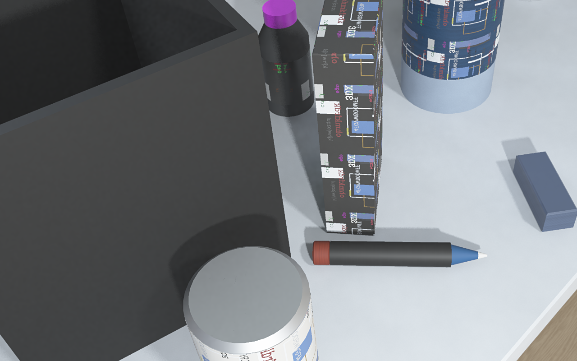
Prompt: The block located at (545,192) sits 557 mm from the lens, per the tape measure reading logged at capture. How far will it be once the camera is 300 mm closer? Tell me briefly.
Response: That comes to 257 mm.

